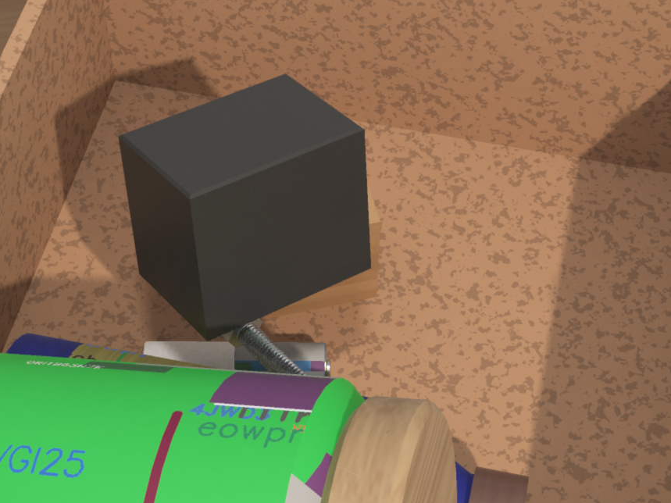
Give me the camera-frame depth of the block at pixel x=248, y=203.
about 370 mm
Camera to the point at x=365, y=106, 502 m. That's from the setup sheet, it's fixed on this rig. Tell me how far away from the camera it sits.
I think there's been a mix-up: it looks like 502 mm, not 502 m.
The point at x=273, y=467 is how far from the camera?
about 291 mm
